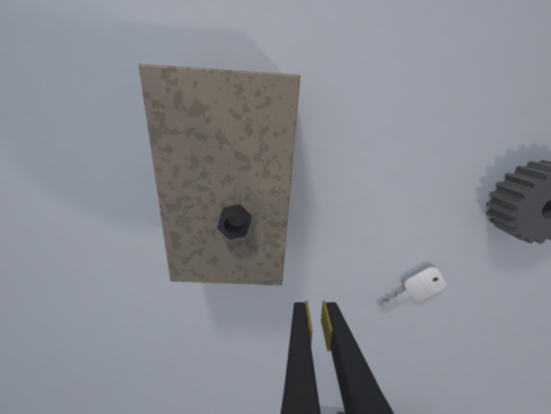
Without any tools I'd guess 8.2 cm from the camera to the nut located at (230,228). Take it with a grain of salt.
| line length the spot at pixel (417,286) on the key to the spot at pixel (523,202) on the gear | 7.6 cm |
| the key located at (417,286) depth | 16.1 cm |
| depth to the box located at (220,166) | 9.6 cm |
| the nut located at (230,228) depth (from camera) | 10.3 cm |
